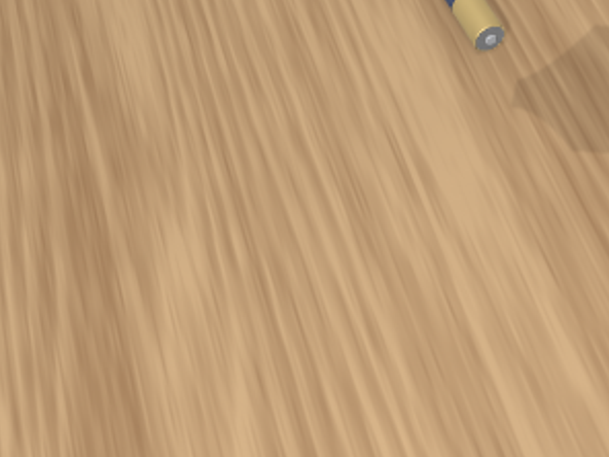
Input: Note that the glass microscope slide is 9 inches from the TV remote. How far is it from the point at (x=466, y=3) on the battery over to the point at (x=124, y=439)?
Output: They're about 8.8 inches apart.
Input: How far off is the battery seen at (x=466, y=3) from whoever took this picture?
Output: 18.4 inches from the camera.
